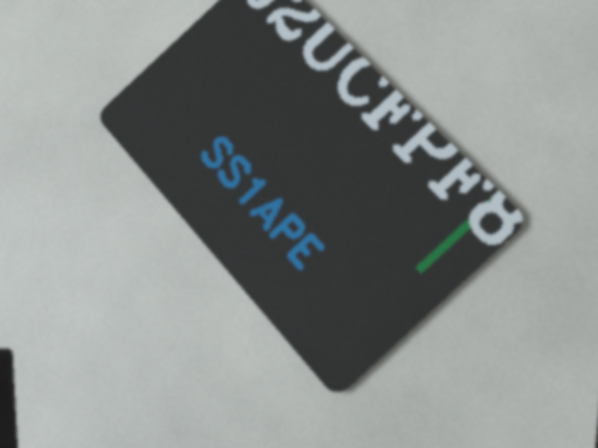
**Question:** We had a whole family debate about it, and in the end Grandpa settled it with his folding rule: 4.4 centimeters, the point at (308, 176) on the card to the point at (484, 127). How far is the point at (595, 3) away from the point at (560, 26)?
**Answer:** ~1 centimeter

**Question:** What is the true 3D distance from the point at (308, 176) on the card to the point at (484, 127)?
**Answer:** 4.4 centimeters

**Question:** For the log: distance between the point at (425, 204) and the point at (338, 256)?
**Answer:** ~2.4 centimeters

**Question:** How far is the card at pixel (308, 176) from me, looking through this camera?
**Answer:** ~20.2 centimeters

